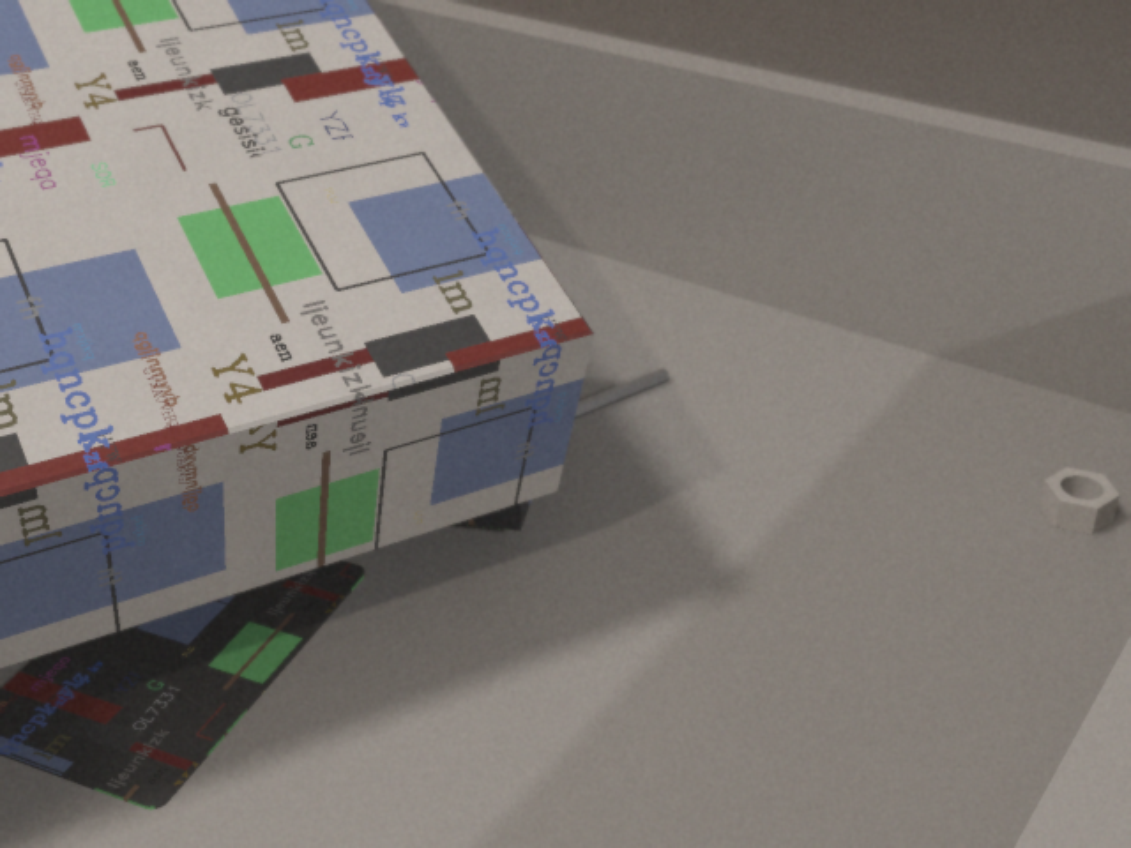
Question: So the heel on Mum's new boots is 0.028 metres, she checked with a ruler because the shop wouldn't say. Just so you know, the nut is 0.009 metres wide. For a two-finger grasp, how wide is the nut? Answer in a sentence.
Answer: The answer is 0.009 metres.

